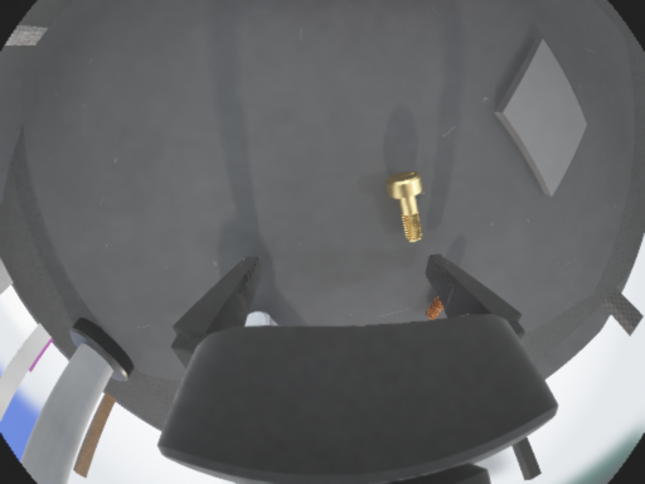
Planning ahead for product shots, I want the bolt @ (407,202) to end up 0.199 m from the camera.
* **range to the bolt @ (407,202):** 0.091 m
